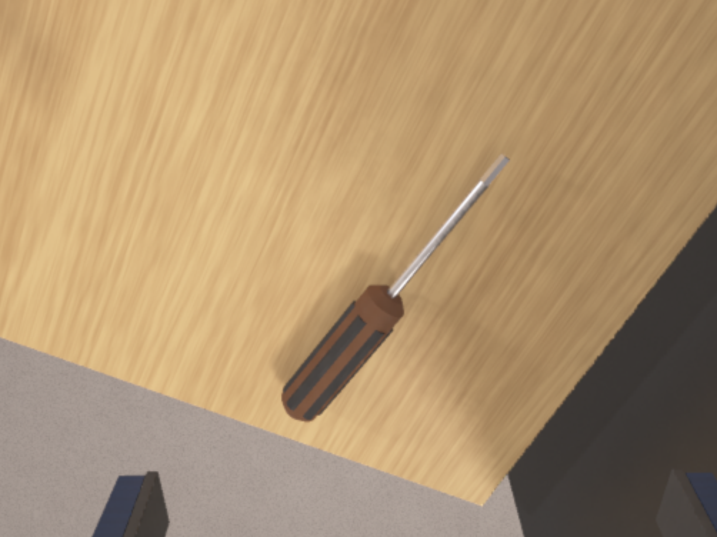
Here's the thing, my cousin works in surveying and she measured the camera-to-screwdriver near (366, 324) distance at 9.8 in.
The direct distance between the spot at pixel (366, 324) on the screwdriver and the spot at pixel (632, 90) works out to 5 in.
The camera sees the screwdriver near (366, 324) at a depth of 9.8 in.
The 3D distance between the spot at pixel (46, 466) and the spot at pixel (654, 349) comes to 57.3 in.
